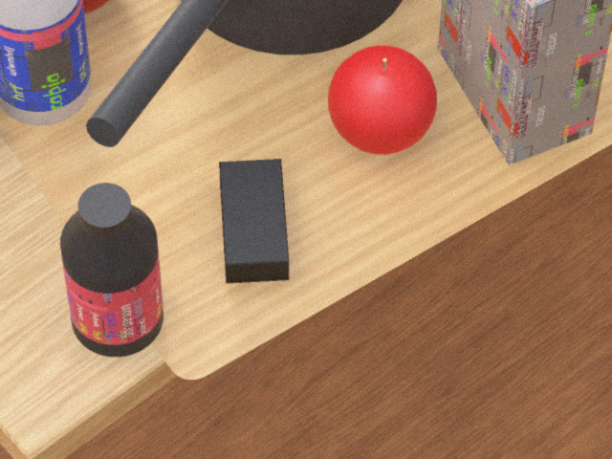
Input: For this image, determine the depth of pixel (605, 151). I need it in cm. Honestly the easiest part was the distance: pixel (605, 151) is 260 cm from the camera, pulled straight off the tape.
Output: That's given as 260 cm.
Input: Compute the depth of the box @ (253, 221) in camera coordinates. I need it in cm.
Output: The camera is 166 cm from the box @ (253, 221).
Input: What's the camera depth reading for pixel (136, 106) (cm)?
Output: It's 158 cm away.
